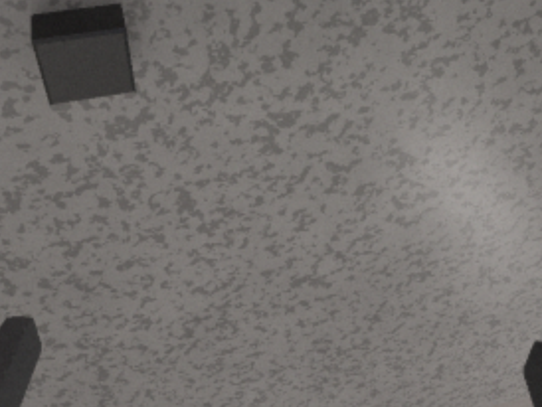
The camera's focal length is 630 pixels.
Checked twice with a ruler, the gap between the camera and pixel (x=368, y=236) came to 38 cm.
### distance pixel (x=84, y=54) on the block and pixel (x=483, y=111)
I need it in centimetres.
20.7 cm

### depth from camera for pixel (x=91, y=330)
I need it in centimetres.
That's 37.4 cm.

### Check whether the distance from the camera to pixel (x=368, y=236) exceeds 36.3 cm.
yes

